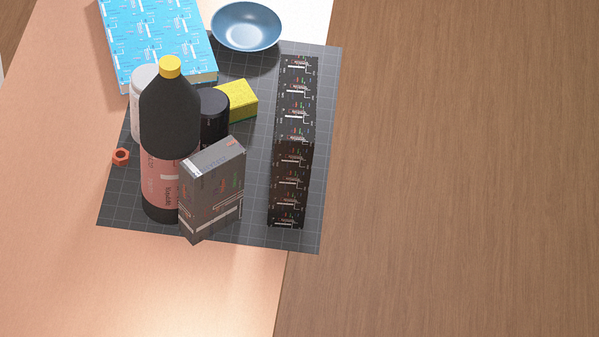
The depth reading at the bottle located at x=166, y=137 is 1.7 meters.
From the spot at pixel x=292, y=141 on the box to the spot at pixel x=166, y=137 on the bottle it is 0.2 meters.
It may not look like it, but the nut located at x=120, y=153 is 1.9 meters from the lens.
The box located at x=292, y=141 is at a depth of 1.7 meters.
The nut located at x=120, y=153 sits 1.9 meters from the camera.
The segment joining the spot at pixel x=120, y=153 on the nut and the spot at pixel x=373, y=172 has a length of 1 meter.
